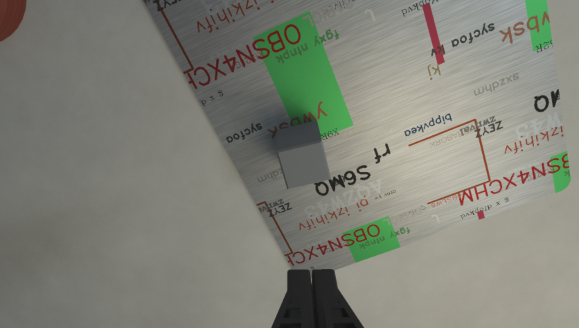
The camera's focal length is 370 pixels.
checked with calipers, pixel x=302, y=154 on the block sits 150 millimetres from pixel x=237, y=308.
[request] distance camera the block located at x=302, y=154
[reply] 184 millimetres
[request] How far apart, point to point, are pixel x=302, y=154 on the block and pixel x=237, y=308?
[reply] 150 millimetres
